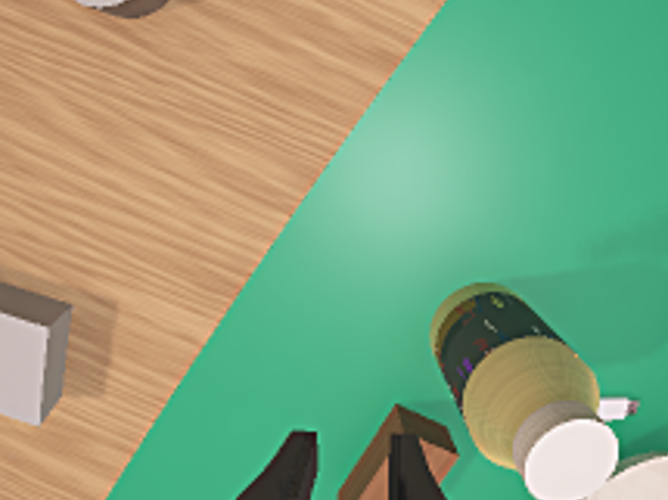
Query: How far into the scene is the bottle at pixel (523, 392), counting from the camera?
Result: 19.6 cm
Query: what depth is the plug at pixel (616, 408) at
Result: 29.5 cm
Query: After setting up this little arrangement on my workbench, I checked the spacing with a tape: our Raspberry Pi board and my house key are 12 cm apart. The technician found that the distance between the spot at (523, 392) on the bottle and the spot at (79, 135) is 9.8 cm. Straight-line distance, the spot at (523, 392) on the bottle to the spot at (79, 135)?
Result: 9.8 cm
